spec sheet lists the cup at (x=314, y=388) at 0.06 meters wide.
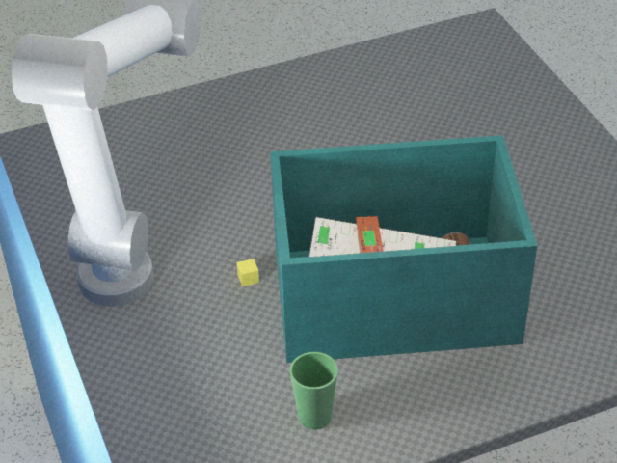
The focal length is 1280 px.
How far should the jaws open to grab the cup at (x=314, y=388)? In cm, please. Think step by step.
Physical size = 6.0 cm (given)
So the width is 6.0 cm.
